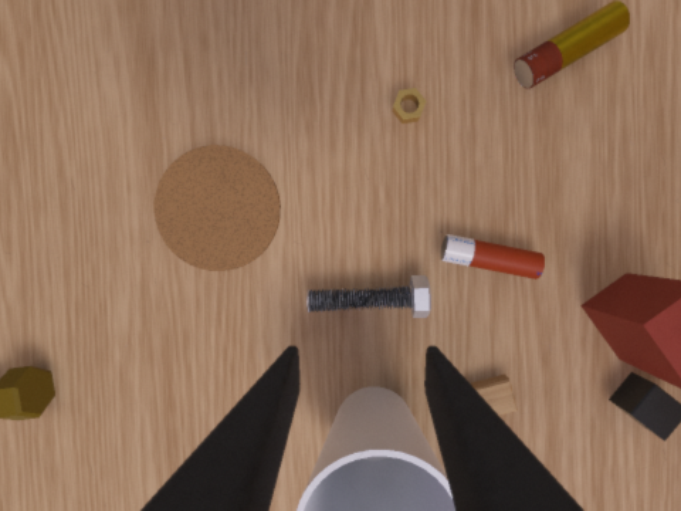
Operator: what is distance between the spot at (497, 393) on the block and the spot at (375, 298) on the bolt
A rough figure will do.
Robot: It comes to 11 cm.
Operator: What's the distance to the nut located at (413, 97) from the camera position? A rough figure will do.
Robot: 26 cm.
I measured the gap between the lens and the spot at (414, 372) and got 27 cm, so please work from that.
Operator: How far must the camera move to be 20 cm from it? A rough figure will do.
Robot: Going by the figure you gave, it's 7 cm.
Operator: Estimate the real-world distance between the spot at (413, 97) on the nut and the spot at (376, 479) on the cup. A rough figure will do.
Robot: Straight line: 25 cm.
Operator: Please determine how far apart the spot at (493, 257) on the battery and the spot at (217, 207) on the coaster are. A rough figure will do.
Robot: Straight line: 19 cm.
